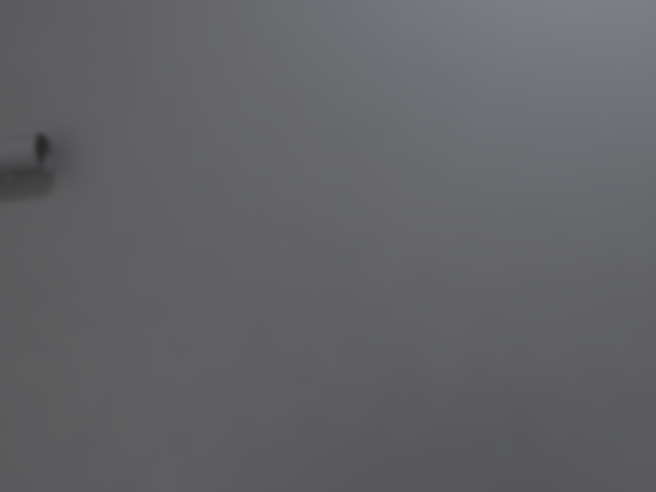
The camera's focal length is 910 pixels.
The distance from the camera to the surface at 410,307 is 15 centimeters.
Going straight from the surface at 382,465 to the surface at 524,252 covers 4 centimeters.
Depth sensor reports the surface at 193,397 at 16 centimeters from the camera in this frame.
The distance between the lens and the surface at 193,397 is 16 centimeters.
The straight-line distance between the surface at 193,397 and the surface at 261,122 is 5 centimeters.
